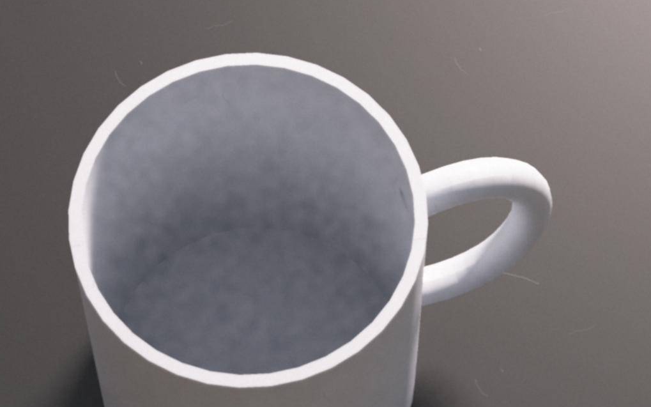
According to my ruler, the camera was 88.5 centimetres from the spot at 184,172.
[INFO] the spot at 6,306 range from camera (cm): 93.3
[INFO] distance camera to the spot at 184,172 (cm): 88.5
